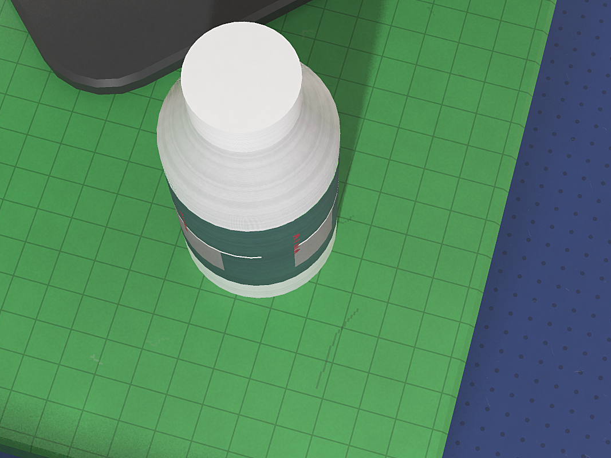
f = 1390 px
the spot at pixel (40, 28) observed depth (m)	0.467
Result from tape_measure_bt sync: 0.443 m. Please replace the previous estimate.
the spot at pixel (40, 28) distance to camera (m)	0.443
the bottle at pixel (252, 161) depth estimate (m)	0.338
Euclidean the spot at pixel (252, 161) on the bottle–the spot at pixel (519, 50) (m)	0.145
